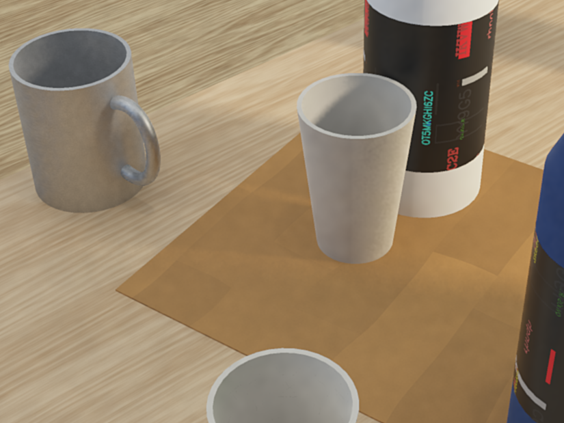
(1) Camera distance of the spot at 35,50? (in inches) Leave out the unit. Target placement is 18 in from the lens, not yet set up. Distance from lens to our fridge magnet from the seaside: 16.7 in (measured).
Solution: 30.7
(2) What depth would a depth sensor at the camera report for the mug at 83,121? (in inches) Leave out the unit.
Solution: 29.1
